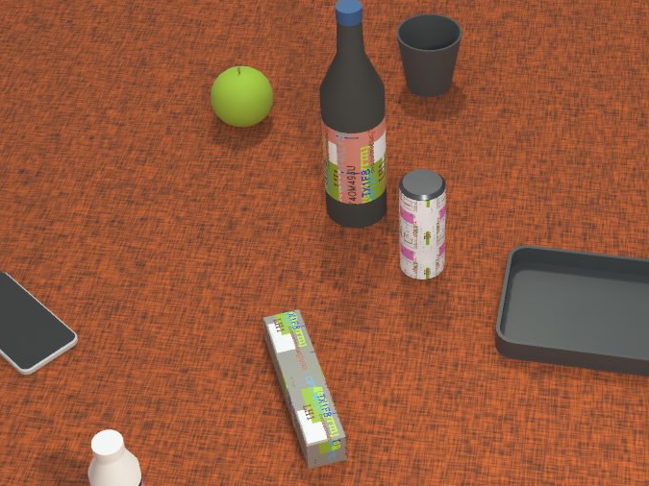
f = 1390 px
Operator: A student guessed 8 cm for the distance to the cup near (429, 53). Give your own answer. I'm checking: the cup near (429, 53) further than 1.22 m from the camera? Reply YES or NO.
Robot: YES.
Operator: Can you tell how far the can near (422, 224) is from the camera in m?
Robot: ~1.58 m.
